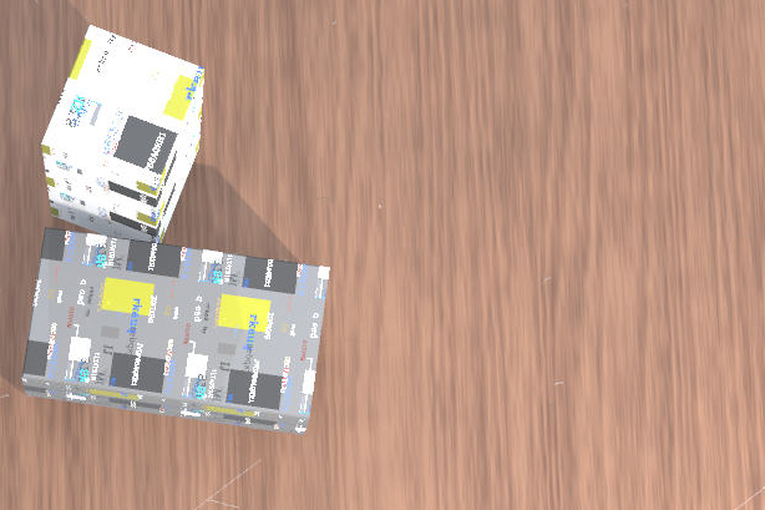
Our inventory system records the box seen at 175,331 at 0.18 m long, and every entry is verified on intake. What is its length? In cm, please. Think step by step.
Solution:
Actual span = 18.0 cm, as given
So the length is 18.0 cm.
